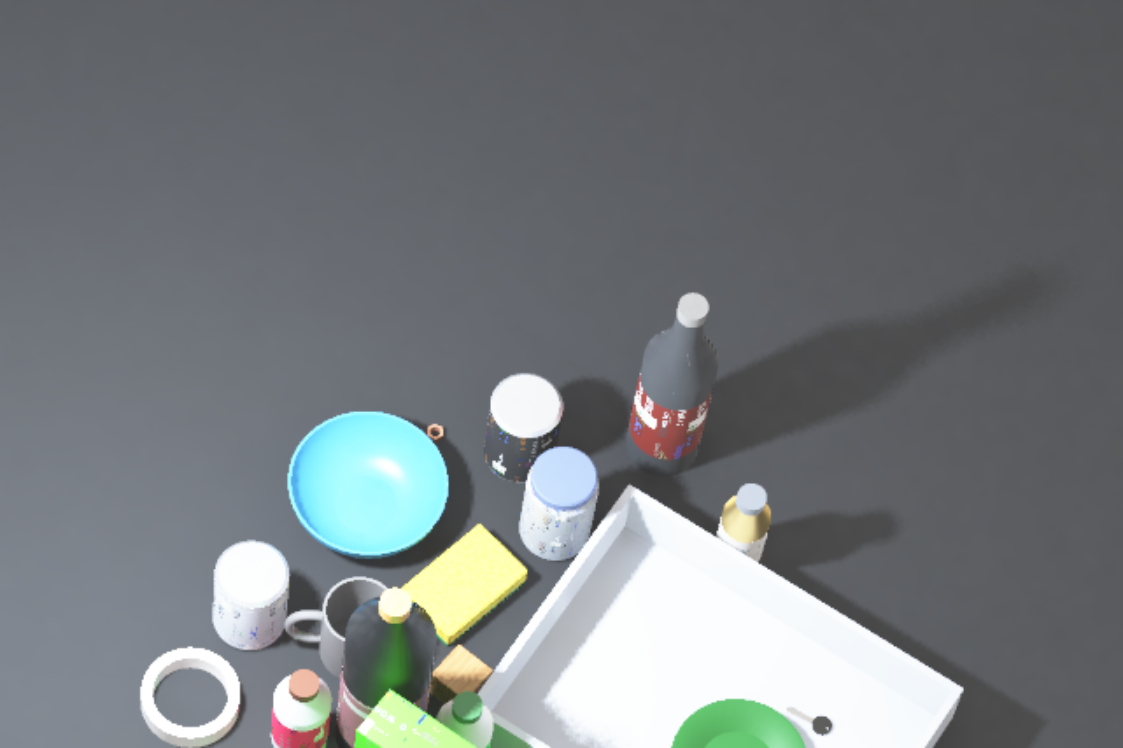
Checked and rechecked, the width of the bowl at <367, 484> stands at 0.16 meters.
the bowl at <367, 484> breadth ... 0.16 meters
